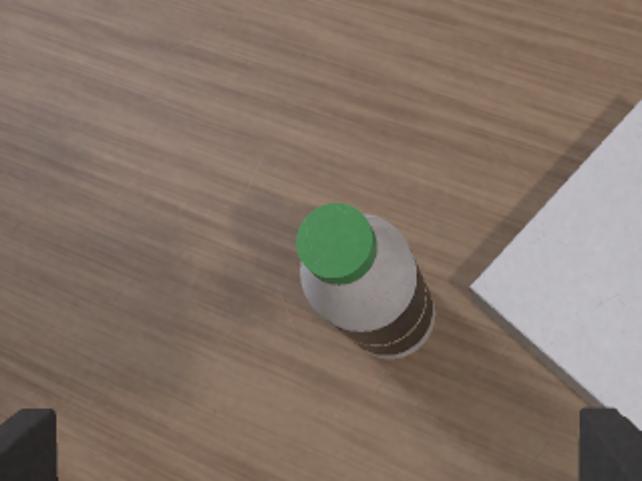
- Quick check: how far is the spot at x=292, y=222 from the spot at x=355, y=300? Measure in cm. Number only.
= 16
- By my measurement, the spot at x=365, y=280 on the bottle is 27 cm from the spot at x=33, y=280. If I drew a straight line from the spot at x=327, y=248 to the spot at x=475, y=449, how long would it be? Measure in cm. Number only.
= 17.9
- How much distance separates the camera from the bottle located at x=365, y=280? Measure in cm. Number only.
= 33.7
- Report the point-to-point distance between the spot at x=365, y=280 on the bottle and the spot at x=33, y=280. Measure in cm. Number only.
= 27
